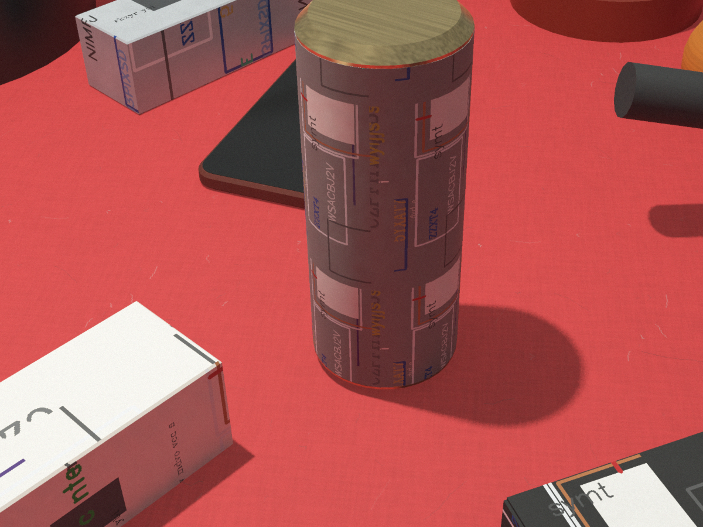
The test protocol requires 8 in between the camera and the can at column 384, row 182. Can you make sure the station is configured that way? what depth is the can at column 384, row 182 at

The camera is 12.2 in from the can at column 384, row 182.

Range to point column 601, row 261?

That's 16.7 in.

